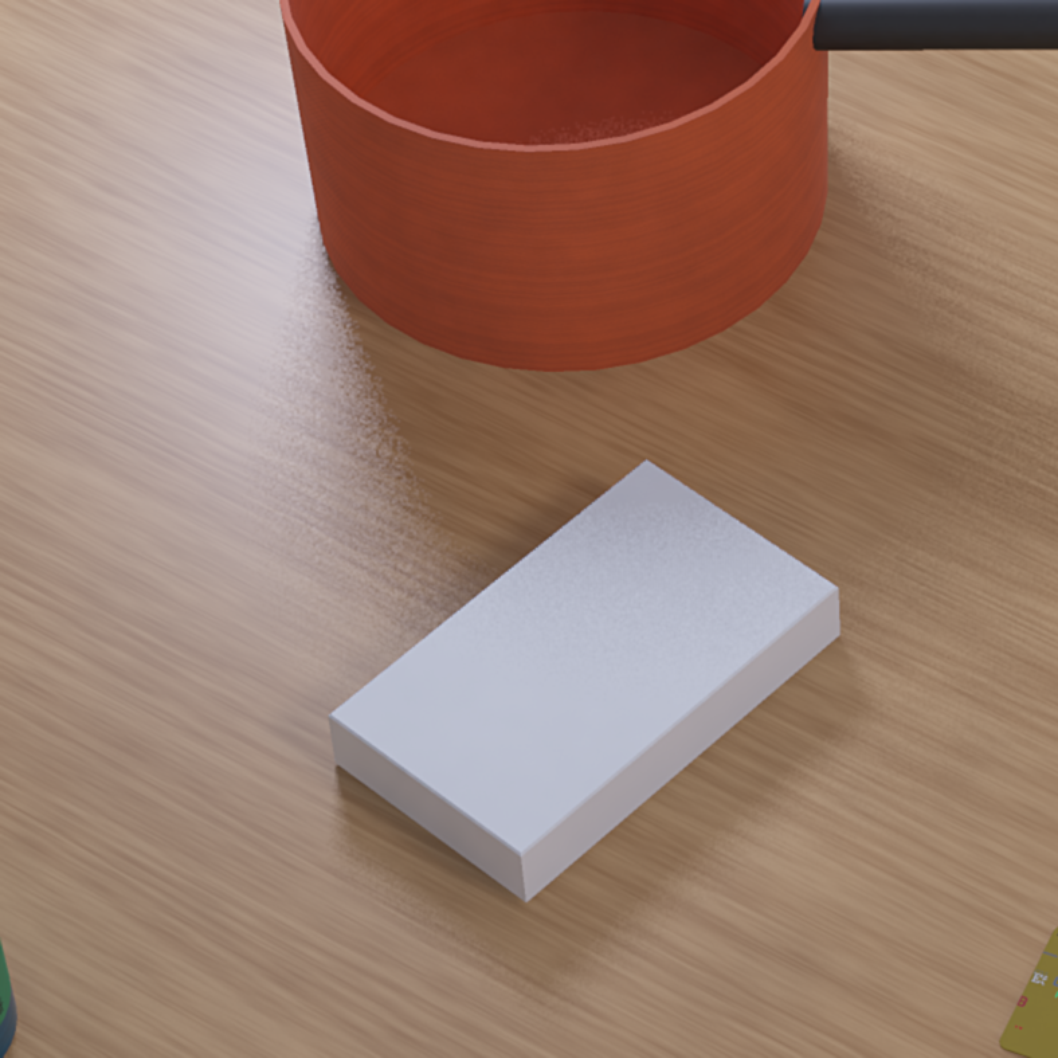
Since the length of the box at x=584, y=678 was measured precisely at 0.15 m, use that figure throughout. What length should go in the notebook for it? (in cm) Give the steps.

Physical size = 15.0 cm (given)
There's nothing to calculate: the length is 15.0 cm.
